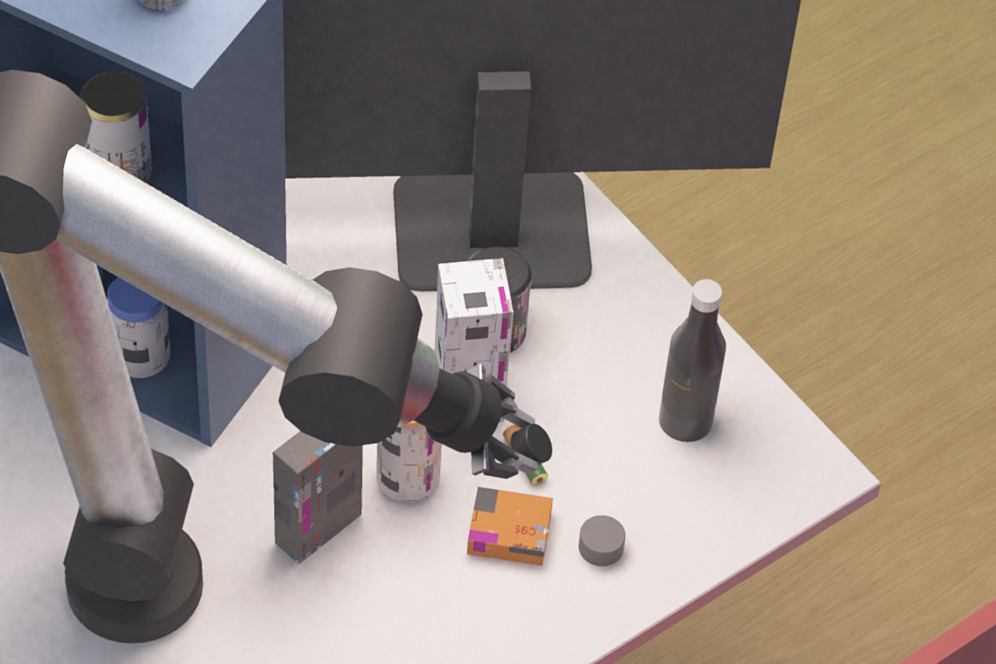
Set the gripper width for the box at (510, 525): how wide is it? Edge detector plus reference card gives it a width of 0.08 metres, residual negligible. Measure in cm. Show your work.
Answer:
Physical size ≈ 8.0 cm, as given
No estimate is needed, so the answer is 8.0 cm.
